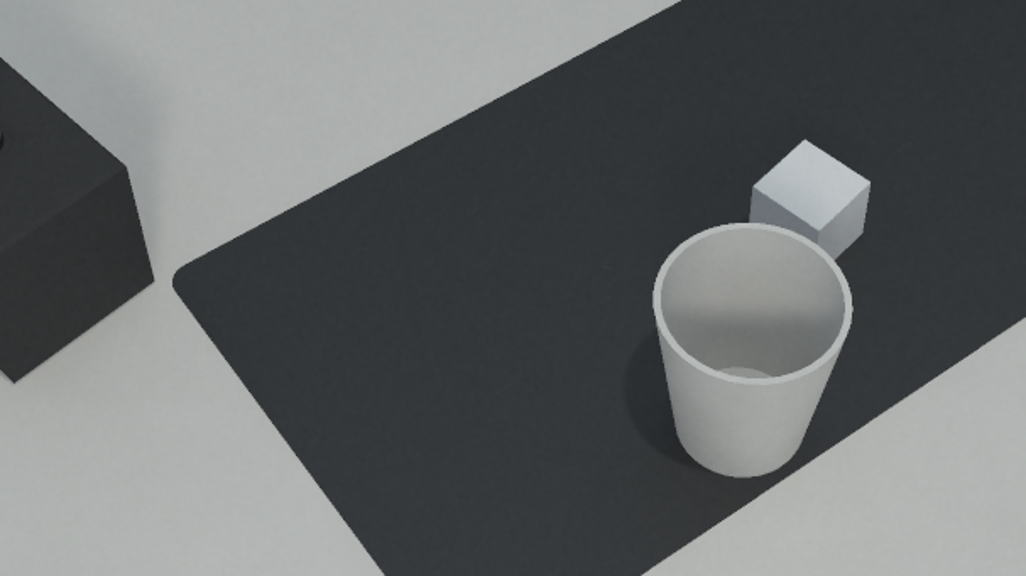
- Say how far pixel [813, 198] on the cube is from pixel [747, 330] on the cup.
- 2.9 inches
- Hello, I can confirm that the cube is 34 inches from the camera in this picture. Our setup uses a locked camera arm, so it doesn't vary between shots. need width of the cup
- 2.8 inches
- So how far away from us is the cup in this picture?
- 32.7 inches
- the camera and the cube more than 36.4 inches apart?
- no
